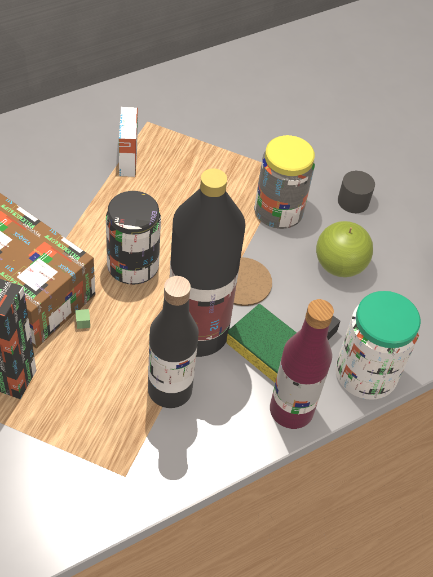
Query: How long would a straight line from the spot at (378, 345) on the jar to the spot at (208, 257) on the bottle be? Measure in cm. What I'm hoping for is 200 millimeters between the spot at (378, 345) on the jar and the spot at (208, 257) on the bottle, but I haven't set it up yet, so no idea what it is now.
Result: About 24.3 cm
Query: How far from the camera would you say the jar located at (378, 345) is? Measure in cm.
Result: About 114.8 cm
